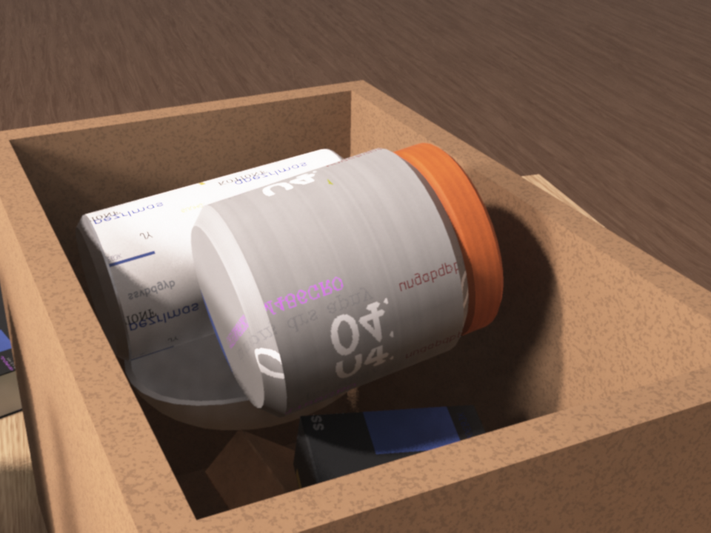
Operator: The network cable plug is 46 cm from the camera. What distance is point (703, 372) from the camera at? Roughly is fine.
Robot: 29 cm
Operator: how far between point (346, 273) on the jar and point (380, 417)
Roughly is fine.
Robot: 8 cm
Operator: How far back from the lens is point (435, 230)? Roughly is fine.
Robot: 34 cm
